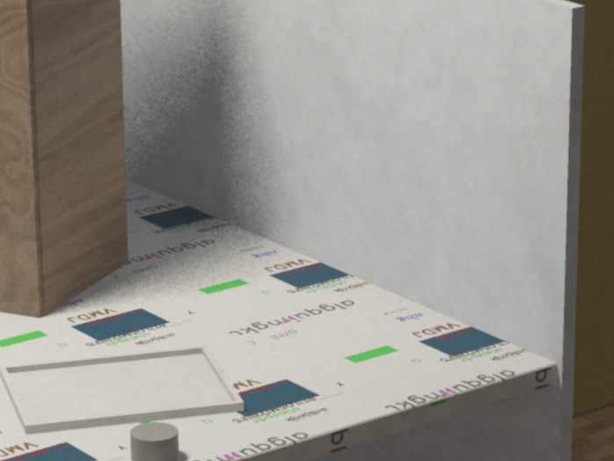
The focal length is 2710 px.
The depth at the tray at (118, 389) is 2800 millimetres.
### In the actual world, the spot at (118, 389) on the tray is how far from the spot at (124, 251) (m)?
0.4 m.

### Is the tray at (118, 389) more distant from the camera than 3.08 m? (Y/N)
N.

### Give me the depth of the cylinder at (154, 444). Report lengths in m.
2.61 m.

